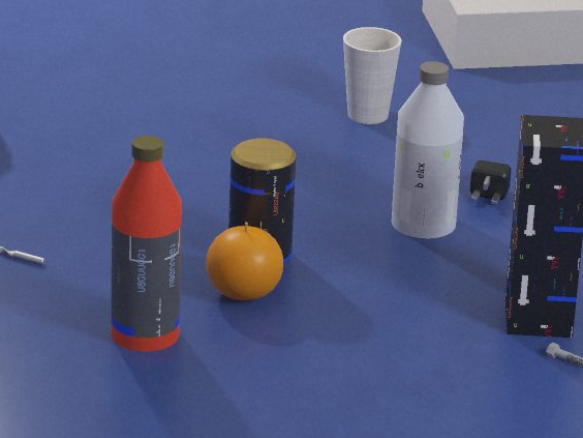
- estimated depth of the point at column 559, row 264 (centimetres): 272
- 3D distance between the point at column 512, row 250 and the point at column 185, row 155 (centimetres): 48
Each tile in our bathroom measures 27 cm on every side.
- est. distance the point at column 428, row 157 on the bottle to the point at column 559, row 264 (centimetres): 23
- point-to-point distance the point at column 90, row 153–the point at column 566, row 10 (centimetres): 61
